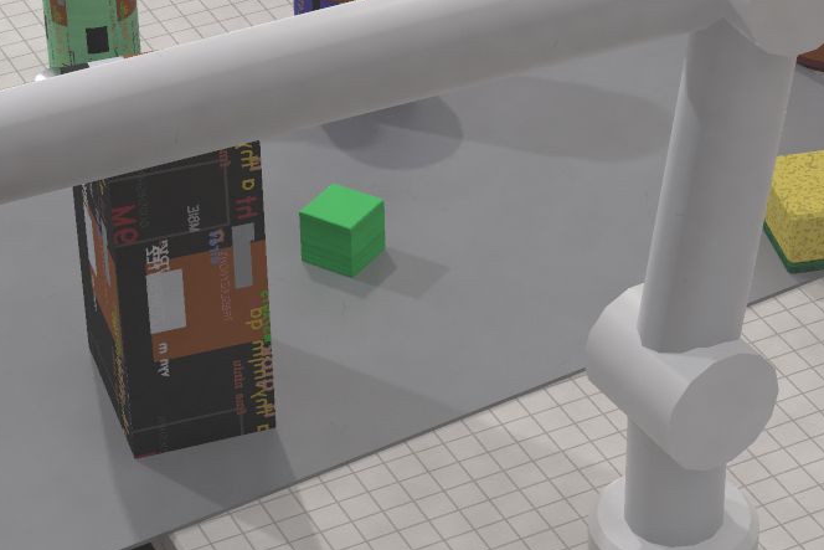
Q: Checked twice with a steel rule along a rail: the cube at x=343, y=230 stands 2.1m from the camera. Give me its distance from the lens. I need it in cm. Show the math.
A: Depth = 210.0 cm (as stated)
No estimate is needed, so the answer is 210.0 cm.
